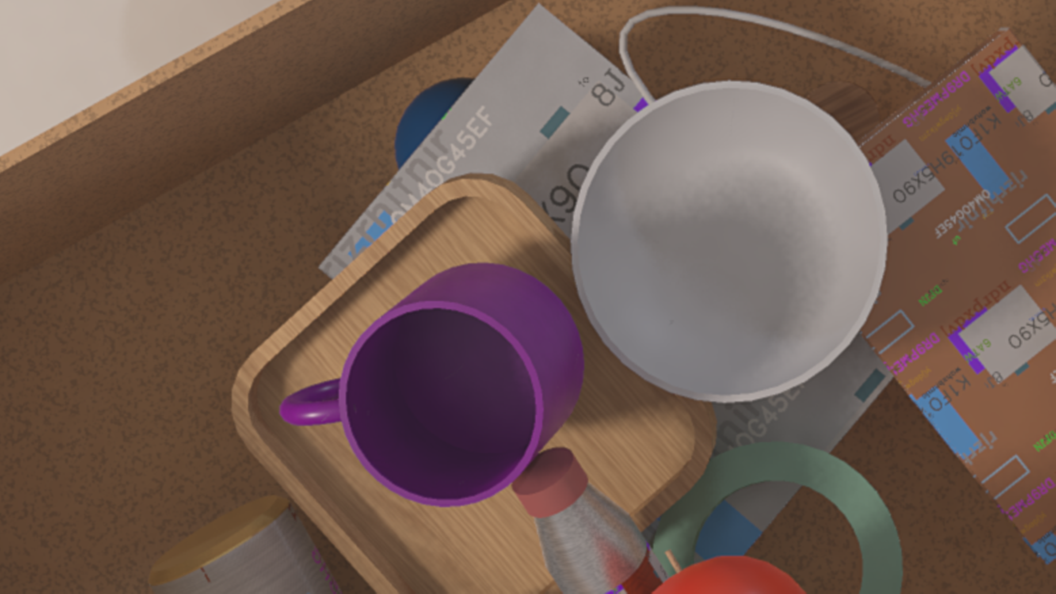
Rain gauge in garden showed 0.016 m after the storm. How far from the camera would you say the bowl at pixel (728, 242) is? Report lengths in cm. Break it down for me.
True size ~ 13.7 cm
Edge pixels: (589, 171), (869, 311)
Apparent size = sqrt((869 - 589)**2 + (311 - 171)**2) = 313 px
Focal length ~ 3330 px
Distance from the camera = focal length * true size / apparent size = 3330 * 13.7 / 313 = 145.8 cm
